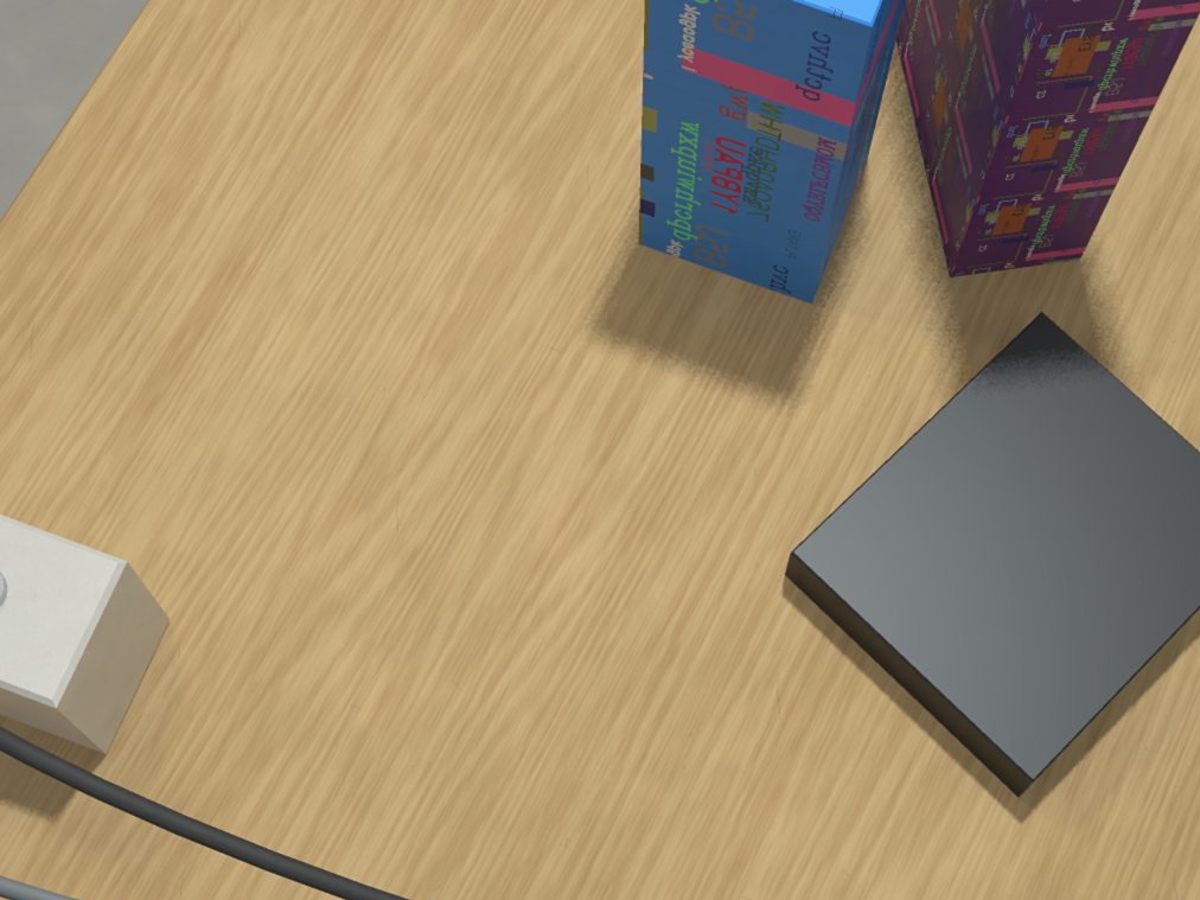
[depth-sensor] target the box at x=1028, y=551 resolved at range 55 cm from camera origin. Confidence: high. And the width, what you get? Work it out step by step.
Distance from the camera ~ 55.0 cm (from the question)
Opposite edges: (898, 681), (1155, 413)
Apparent size = sqrt((1155 - 898)**2 + (681 - 413)**2) = 371 px
Focal length ~ 2050 px
Physical size = distance from the camera * apparent size / focal length = 55.0 * 371 / 2050 = 10.0 cm
